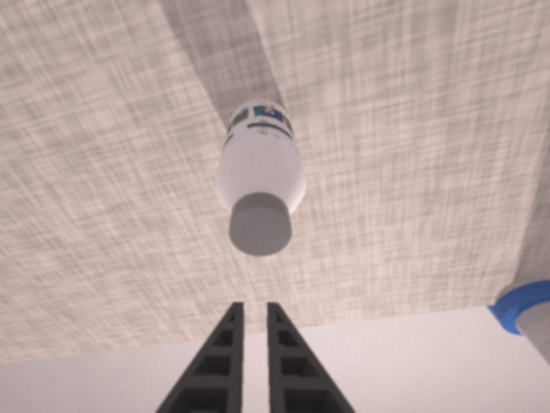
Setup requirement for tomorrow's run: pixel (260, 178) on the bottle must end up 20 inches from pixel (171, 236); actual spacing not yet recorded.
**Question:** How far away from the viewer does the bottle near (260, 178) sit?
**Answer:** The bottle near (260, 178) has a depth from the camera of 5.6 inches.

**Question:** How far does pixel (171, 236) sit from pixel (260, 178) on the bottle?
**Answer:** Pixel (260, 178) on the bottle and pixel (171, 236) are 8.4 inches apart.

